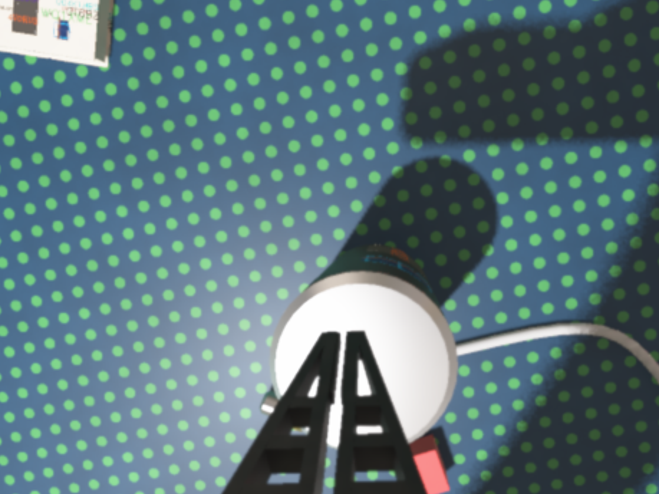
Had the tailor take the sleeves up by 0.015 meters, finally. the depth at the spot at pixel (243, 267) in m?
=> Looks like 0.268 meters.
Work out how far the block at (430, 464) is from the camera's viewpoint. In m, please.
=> Maybe 0.244 meters.
